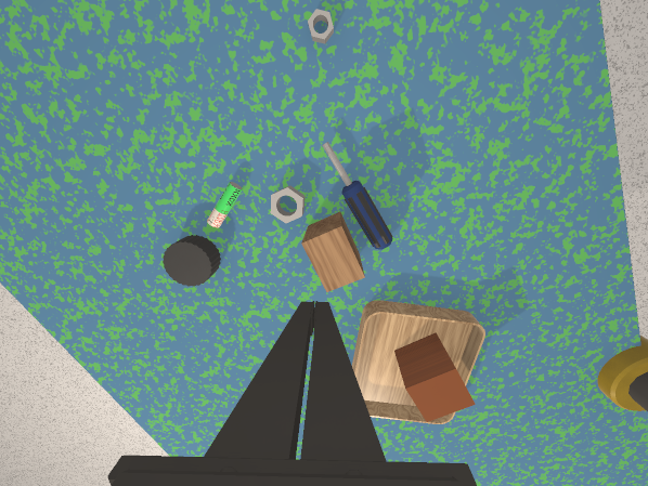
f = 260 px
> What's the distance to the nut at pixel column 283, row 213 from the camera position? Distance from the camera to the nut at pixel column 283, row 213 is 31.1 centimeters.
31.1 centimeters.
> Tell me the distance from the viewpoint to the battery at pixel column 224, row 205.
About 30.8 centimeters.
